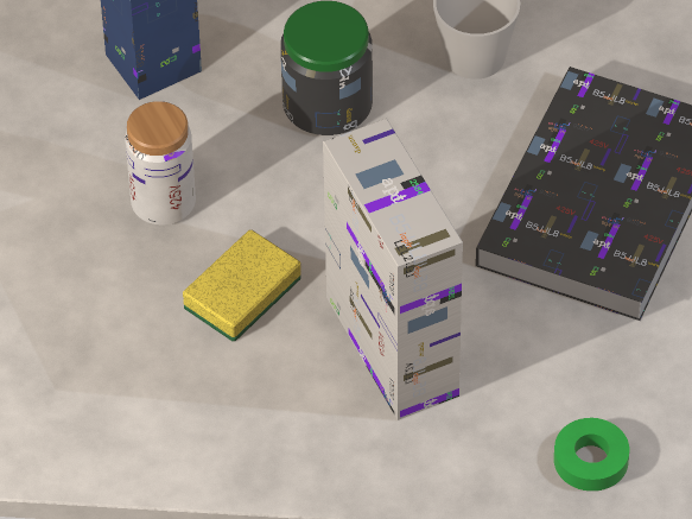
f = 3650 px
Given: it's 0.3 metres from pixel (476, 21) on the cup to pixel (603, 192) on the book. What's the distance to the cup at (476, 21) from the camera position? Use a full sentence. The cup at (476, 21) sits 4.26 metres from the camera.
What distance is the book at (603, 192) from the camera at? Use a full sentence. The z-distance from the camera to the book at (603, 192) is 4.09 metres.
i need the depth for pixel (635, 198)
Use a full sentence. The camera depth at pixel (635, 198) is 4.08 metres.
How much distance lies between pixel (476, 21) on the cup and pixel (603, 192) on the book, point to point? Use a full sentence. Measured point to point, pixel (476, 21) on the cup and pixel (603, 192) on the book are 0.3 metres apart.
